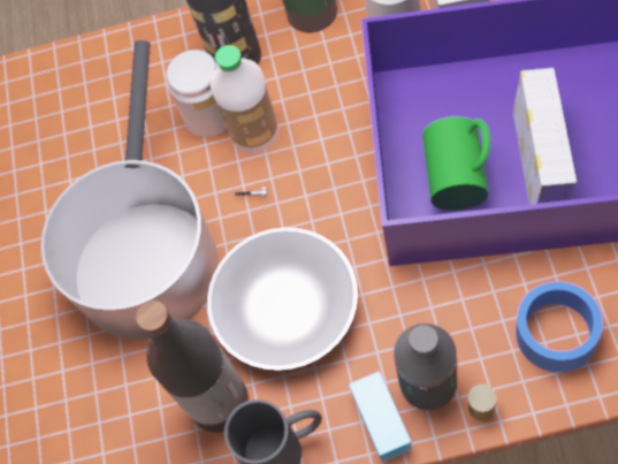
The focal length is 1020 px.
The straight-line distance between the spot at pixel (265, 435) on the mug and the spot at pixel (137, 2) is 68 inches.
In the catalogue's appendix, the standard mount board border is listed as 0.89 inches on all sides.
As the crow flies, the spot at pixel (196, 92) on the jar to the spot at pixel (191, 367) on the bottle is 16 inches.
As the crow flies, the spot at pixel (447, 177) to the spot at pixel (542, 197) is 5 inches.
